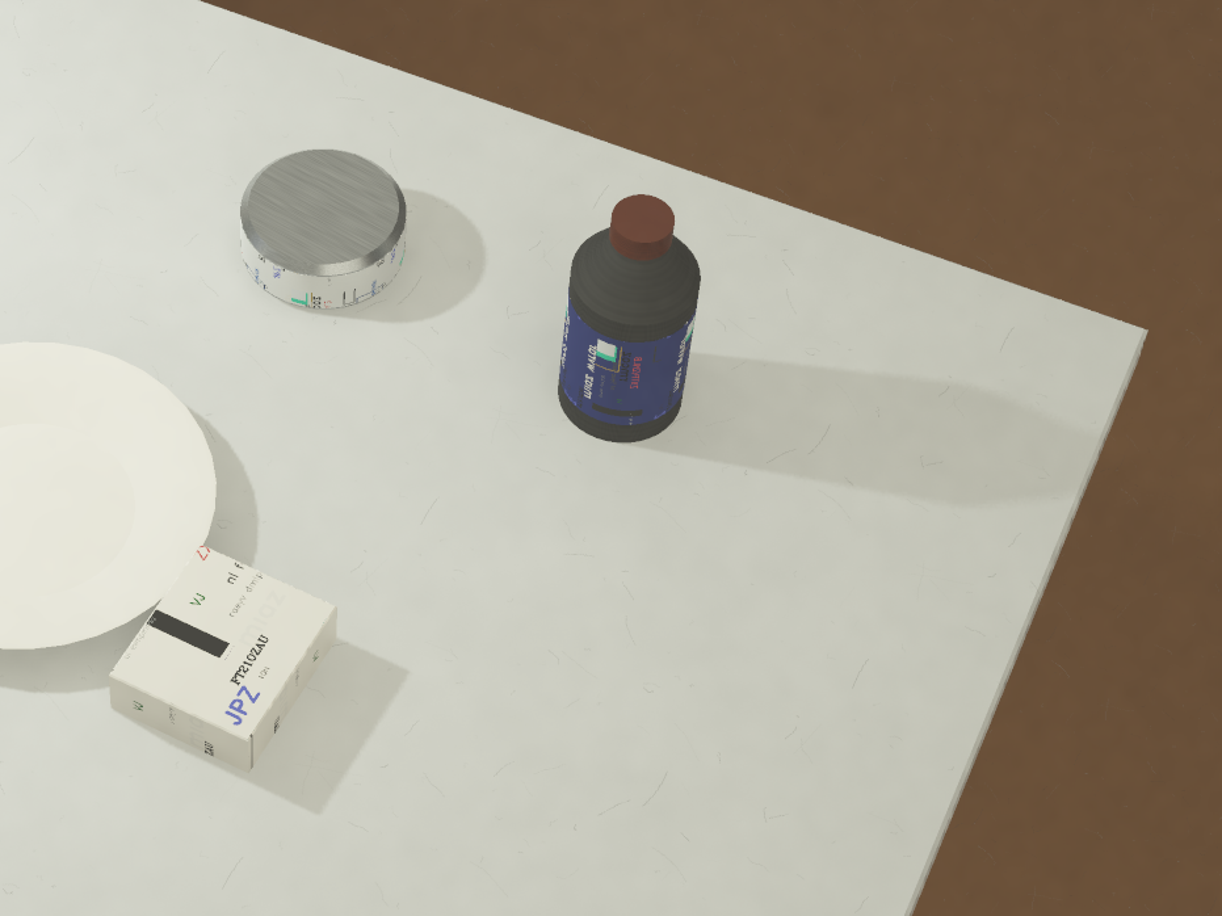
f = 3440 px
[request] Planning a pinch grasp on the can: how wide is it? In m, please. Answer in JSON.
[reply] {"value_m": 0.08}
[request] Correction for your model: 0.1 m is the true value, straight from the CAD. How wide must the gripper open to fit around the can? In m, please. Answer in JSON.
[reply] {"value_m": 0.1}
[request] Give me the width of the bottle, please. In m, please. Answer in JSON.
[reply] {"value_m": 0.07}
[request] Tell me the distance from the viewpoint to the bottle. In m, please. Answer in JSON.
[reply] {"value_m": 1.97}
